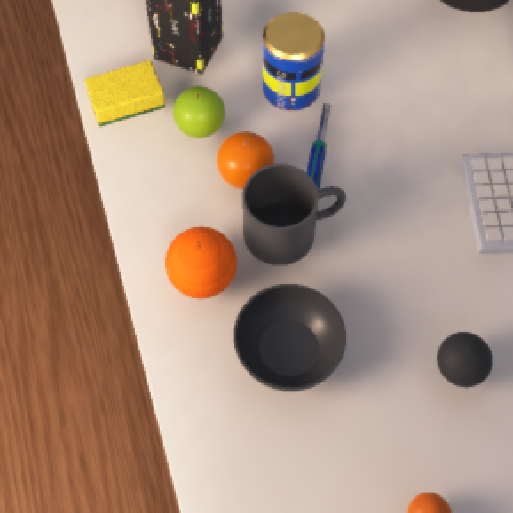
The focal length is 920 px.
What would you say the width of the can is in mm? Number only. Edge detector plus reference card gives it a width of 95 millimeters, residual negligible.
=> 95
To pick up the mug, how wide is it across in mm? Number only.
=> 127
